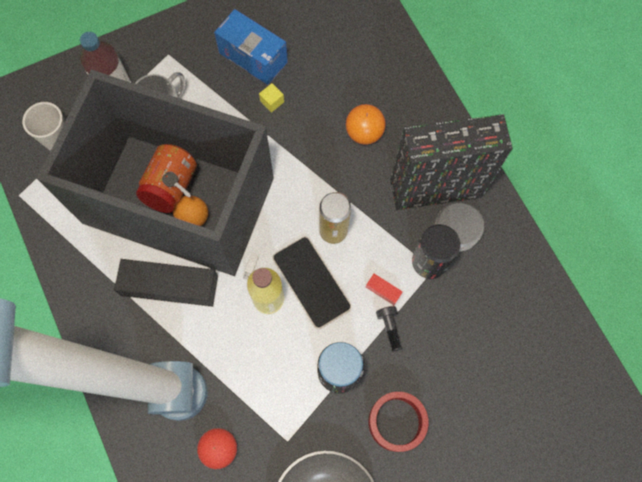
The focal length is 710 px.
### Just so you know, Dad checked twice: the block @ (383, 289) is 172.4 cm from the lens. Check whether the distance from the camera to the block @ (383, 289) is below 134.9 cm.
nope

